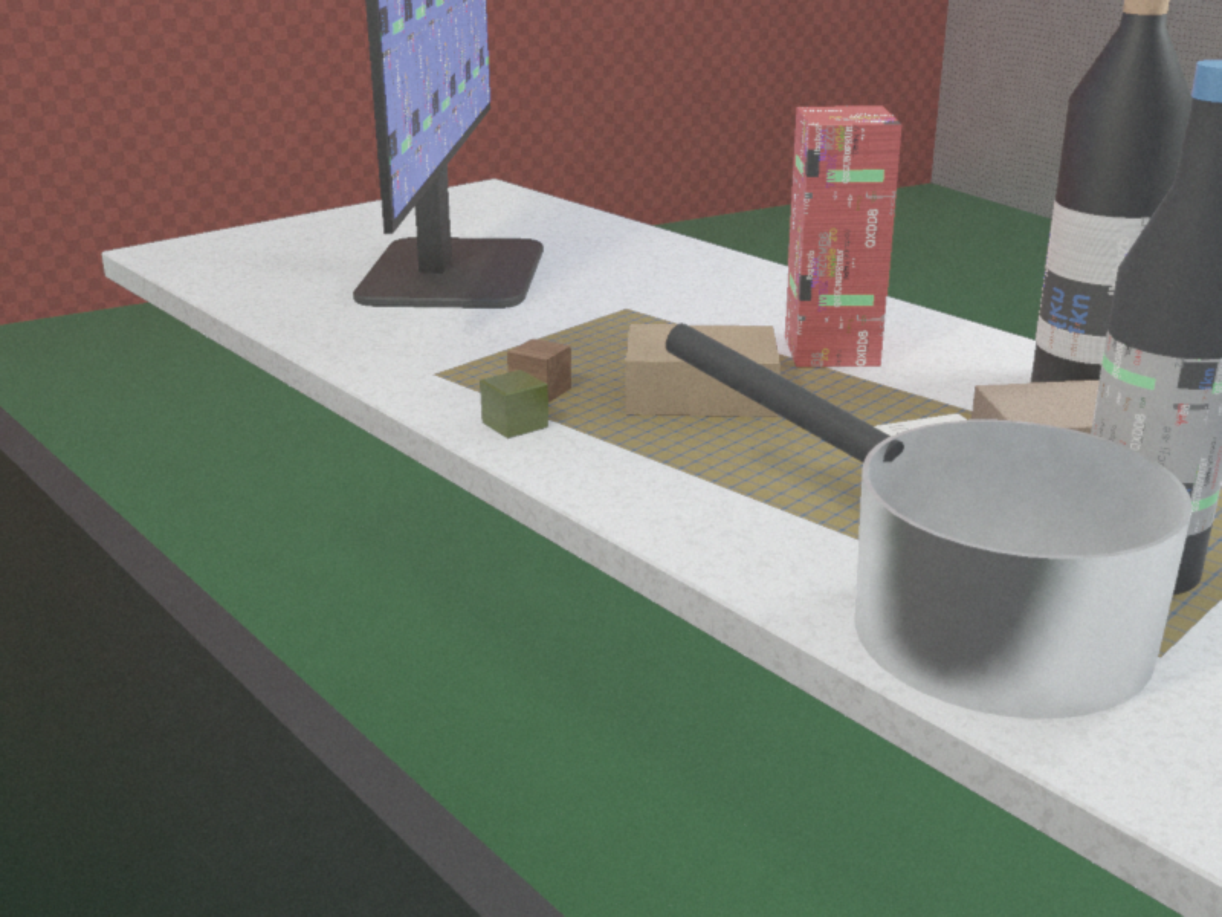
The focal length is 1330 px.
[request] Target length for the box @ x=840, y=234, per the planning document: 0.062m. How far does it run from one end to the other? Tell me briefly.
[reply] Maybe 0.214m.
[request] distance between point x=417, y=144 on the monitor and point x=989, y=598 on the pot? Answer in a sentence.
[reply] They're about 0.714m apart.
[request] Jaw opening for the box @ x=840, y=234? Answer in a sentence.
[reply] My estimate is 0.084m.
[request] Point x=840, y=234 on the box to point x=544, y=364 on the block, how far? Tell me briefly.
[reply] Straight line: 0.266m.
